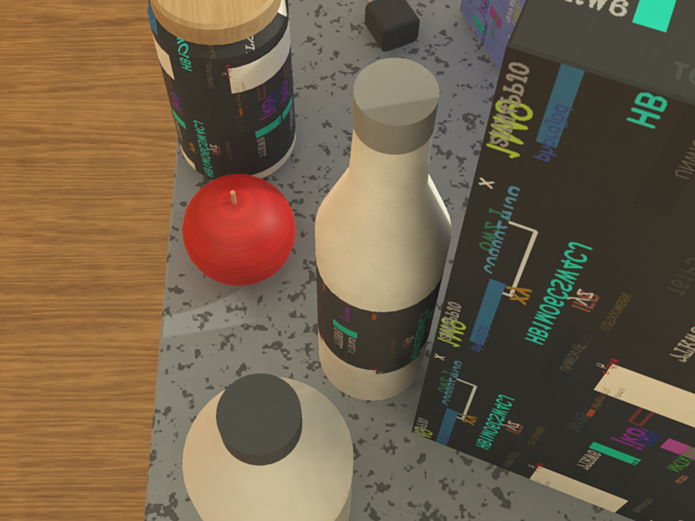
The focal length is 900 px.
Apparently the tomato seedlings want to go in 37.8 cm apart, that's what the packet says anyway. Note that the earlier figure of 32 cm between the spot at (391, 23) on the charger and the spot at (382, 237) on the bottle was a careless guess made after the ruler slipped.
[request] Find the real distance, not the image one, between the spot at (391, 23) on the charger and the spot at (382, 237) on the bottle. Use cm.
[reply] 28.7
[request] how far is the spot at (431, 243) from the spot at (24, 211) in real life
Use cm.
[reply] 131
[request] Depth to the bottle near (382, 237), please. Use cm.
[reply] 36.2
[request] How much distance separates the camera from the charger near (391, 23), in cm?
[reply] 60.6
